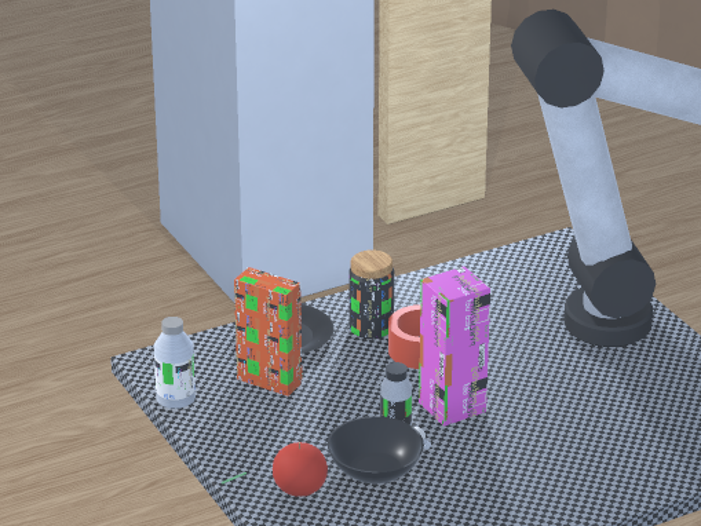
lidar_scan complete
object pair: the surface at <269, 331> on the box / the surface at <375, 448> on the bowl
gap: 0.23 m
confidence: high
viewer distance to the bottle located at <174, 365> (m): 3.31
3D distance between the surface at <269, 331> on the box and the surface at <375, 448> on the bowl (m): 0.23
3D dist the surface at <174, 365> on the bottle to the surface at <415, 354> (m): 0.36
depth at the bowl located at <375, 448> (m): 3.25
